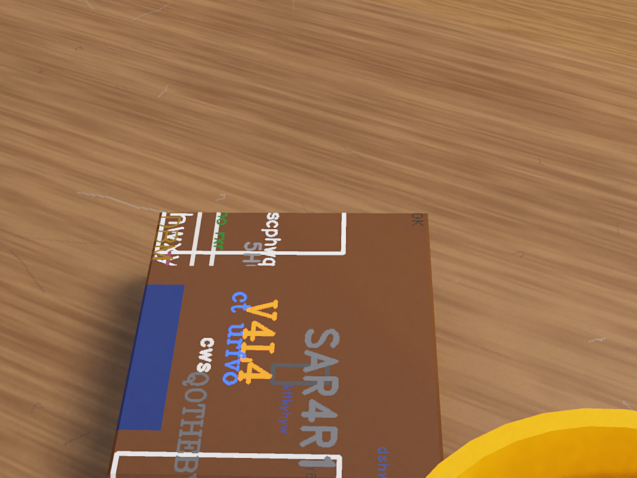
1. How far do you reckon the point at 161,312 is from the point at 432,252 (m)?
Approximately 0.087 m.
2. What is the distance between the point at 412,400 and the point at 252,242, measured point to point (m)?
Approximately 0.064 m.
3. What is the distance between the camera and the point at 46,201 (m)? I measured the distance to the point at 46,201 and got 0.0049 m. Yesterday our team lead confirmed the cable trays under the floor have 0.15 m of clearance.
Roughly 0.31 m. The 0.0049 m figure must have the wrong number or unit.
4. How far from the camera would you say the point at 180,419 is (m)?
Approximately 0.223 m.
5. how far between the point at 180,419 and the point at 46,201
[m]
Approximately 0.116 m.
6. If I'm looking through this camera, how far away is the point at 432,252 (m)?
Approximately 0.291 m.
